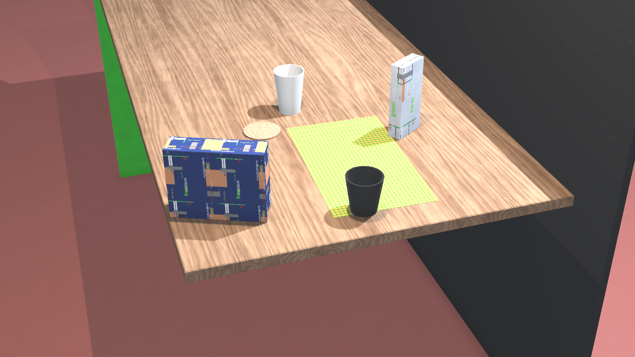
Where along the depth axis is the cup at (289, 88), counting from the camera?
2.16m
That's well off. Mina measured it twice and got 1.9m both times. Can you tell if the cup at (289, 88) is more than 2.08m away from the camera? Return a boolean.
false
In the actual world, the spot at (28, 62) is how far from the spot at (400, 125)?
2.84m
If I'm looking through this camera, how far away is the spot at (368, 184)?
1.62m
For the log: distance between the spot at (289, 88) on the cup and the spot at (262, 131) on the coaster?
0.12m
